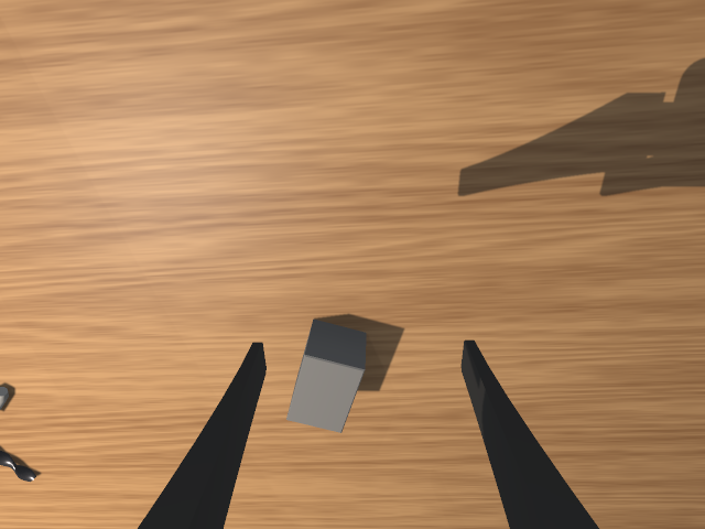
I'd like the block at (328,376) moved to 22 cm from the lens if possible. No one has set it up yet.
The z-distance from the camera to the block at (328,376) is 29 cm.
